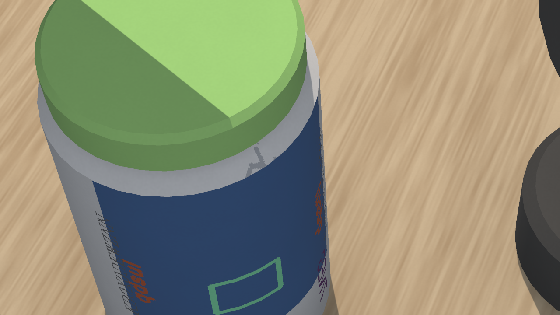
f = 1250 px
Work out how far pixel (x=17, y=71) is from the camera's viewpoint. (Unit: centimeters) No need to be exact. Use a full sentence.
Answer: Seen from the camera, pixel (x=17, y=71) lies at a depth of 51 centimeters.
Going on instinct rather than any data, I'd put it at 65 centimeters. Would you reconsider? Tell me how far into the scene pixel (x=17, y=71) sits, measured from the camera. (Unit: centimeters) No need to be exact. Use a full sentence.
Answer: The depth of pixel (x=17, y=71) is 51 centimeters.
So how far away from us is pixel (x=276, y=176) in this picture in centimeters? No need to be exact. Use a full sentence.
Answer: Relative to the camera, pixel (x=276, y=176) sits at a depth of 34 centimeters.
